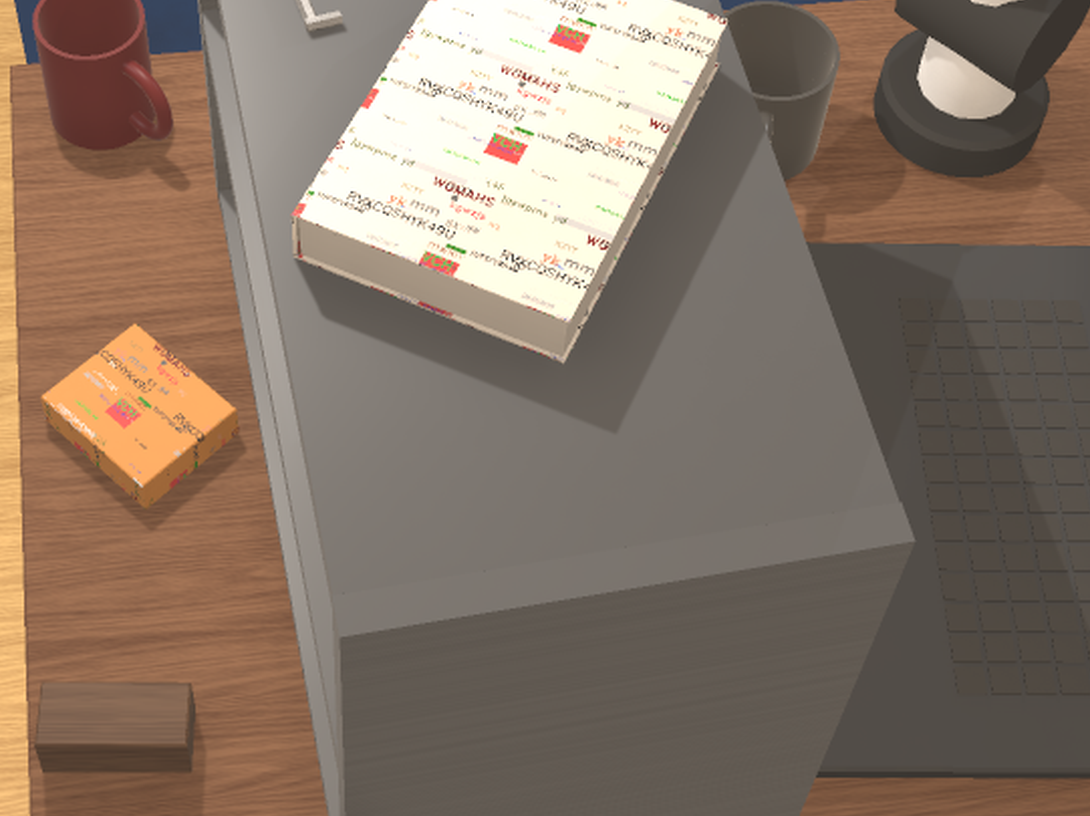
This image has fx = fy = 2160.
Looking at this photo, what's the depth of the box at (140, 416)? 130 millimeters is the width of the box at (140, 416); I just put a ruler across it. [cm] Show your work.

Actual span = 13.0 cm (your figure)
Edges: (83, 362), (197, 465)
Span in pixels = sqrt((197 - 83)^2 + (465 - 362)^2) = 154 px
Distance = focal length * actual span / span in pixels = 2160 * 13.0 / 154 = 182.3 cm
